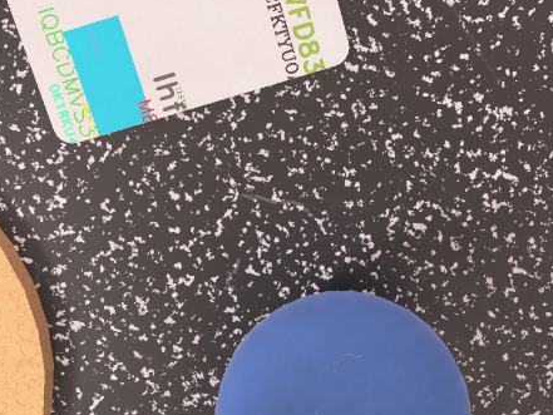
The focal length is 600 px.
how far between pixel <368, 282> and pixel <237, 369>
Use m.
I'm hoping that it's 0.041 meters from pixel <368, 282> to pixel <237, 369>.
About 0.034 meters.

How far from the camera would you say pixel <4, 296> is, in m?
About 0.111 meters.

